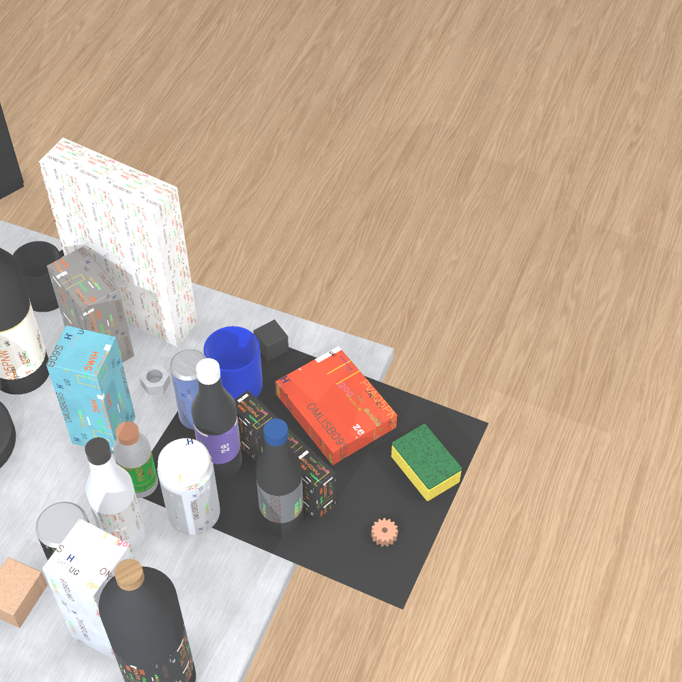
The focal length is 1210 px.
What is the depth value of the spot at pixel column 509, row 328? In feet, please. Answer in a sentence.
The camera is separated from the spot at pixel column 509, row 328 by 8.8 ft.
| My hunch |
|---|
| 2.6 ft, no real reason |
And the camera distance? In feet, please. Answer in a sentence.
The camera is separated from the spot at pixel column 509, row 328 by 8.8 ft.
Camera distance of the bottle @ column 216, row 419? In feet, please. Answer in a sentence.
The bottle @ column 216, row 419 has a depth from the camera of 5.2 ft.
